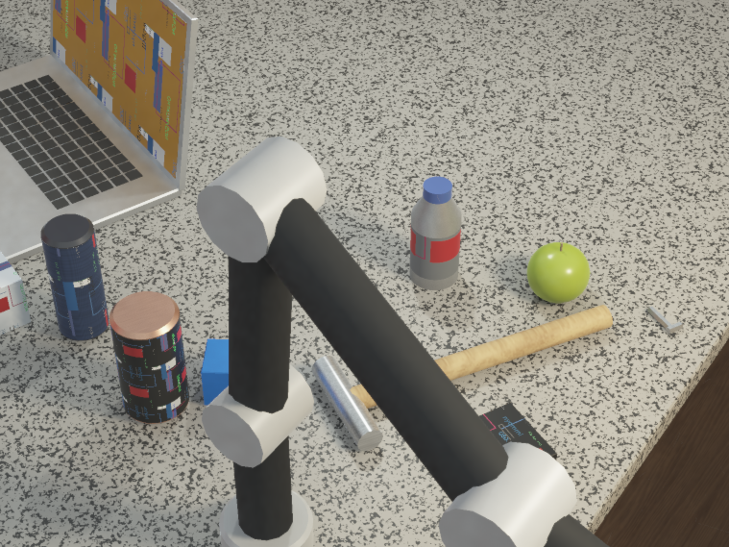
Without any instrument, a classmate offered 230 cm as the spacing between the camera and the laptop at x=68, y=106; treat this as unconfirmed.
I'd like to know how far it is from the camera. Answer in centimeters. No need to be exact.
The depth of the laptop at x=68, y=106 is 176 cm.
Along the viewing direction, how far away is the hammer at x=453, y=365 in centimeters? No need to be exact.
The camera sees the hammer at x=453, y=365 at a depth of 140 cm.
